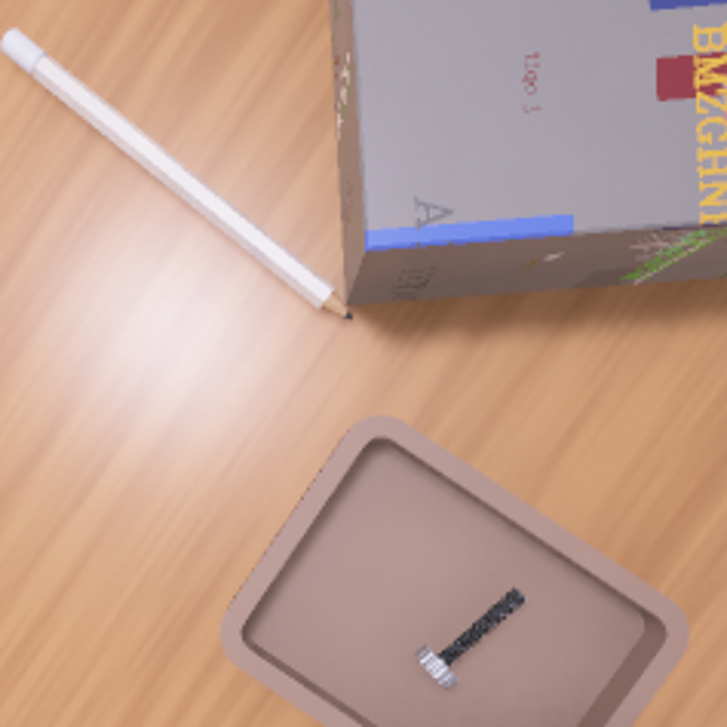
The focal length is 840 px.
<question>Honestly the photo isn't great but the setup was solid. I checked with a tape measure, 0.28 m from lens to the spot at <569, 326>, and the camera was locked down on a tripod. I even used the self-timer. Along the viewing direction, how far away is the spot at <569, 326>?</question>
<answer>0.28 m.</answer>
